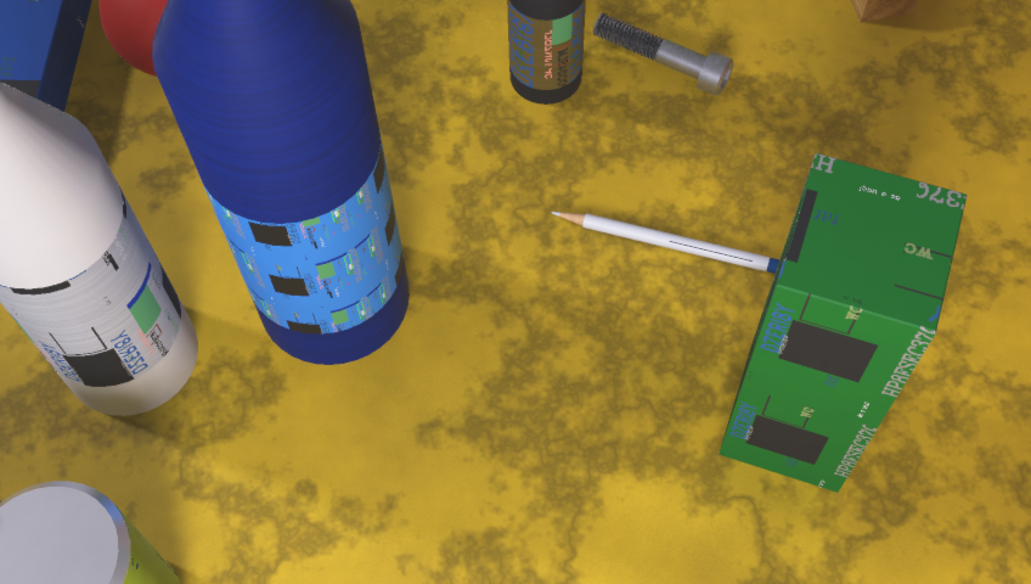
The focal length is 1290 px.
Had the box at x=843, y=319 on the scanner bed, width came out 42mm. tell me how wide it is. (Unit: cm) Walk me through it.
Actual size ≈ 4.2 cm, as given
Answer: 4.2 cm
